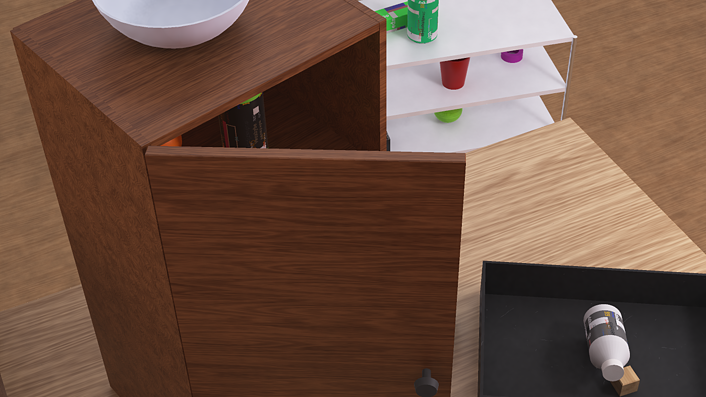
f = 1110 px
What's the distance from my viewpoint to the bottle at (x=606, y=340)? 5.2 feet.
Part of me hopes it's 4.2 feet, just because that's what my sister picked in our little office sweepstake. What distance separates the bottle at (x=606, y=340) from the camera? 5.2 feet.
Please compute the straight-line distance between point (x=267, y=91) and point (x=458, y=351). 1.7 feet.
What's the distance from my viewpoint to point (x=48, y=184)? 10.5 feet.
